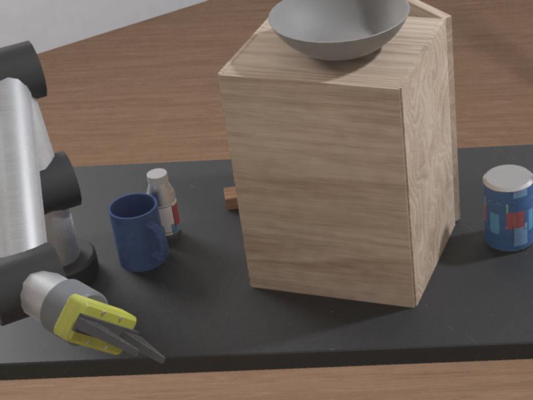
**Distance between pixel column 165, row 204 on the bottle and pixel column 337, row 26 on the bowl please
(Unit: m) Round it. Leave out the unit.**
0.4

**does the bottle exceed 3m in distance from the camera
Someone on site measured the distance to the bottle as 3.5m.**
yes

